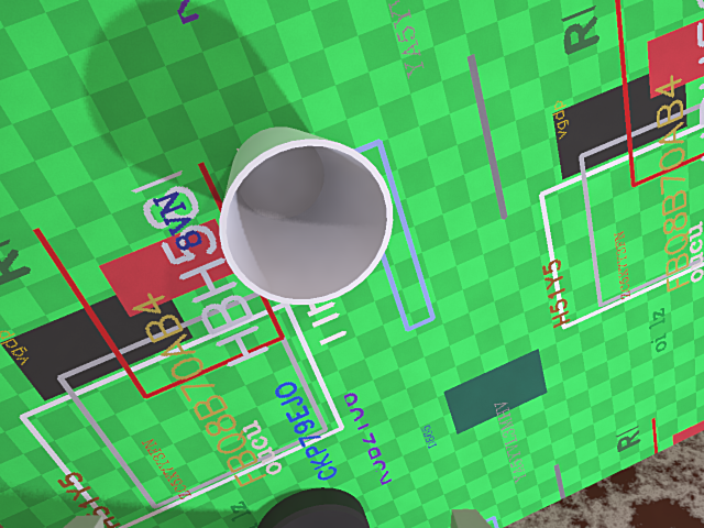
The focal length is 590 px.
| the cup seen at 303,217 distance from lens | 0.352 m. |
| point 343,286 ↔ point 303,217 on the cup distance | 0.075 m. |
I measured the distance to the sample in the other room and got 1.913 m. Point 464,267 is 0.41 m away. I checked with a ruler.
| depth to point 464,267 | 0.41 m. |
